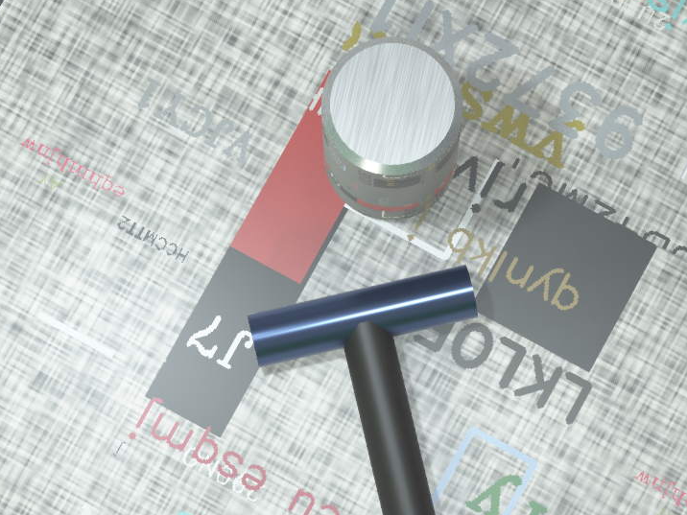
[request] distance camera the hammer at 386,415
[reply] 1.7 m
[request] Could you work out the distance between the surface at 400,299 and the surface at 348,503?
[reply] 0.1 m
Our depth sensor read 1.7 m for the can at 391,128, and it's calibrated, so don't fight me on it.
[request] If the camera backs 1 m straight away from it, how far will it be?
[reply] 2.7 m
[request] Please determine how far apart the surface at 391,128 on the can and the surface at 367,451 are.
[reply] 0.2 m
